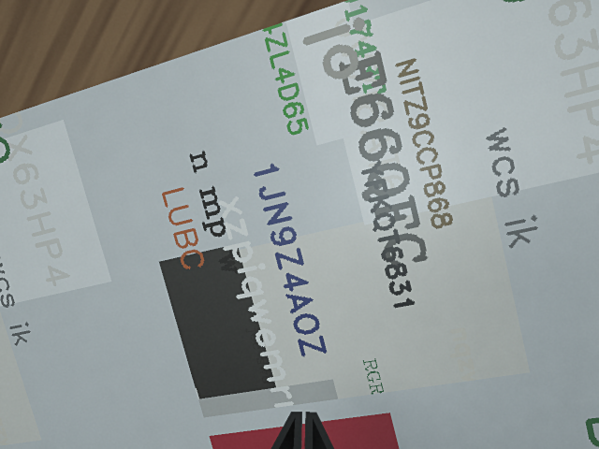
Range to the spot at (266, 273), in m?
0.16 metres

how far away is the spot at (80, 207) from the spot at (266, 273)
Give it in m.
0.069 metres

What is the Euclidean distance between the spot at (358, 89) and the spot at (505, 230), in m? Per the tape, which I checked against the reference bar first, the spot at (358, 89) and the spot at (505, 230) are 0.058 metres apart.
0.058 metres

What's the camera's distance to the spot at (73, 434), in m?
0.185 metres

